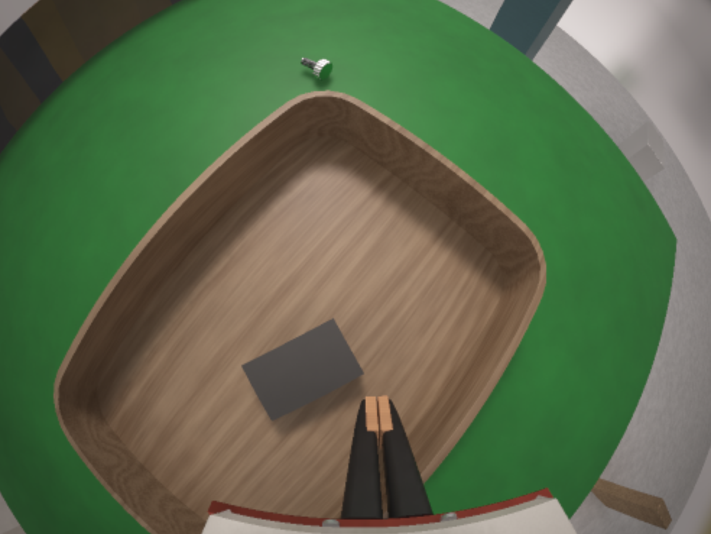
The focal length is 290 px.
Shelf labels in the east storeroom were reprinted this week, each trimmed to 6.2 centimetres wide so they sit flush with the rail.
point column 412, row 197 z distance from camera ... 19.8 centimetres.
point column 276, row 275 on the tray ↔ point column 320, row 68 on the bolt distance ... 18.1 centimetres.
